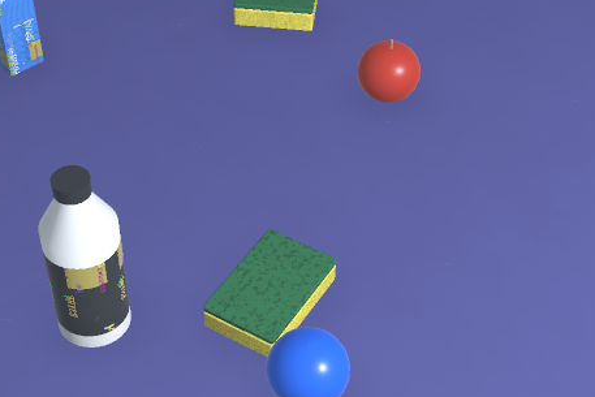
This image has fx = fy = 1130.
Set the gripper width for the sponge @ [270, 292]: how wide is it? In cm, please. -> It measures about 7.4 centimetres.
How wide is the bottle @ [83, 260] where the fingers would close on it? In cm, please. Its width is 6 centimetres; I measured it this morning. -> 6 centimetres wide.
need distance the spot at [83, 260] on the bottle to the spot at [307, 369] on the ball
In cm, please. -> I get 19.2 centimetres.
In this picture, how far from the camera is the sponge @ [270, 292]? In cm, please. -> The depth is 95.9 centimetres.
